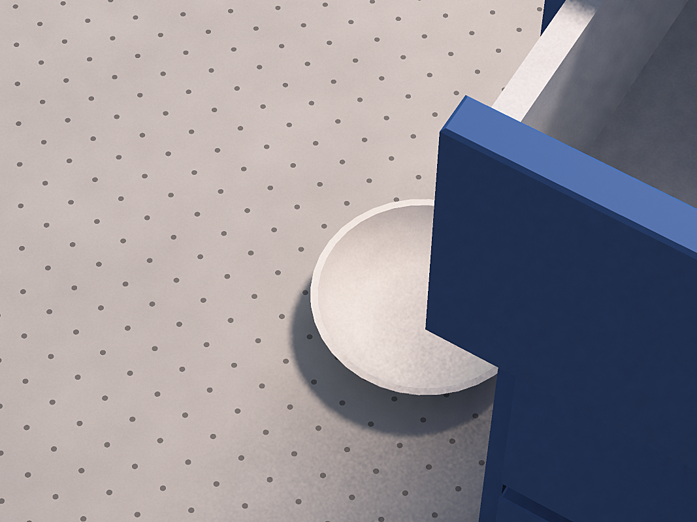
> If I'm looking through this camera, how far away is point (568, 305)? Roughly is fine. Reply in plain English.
About 58 centimeters.
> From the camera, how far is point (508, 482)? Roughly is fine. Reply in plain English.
The camera is 84 centimeters from point (508, 482).
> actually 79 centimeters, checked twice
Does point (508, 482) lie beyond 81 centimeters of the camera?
No.
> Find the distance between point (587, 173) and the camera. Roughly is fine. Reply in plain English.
It's 52 centimeters away.
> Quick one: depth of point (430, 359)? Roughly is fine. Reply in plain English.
94 centimeters.
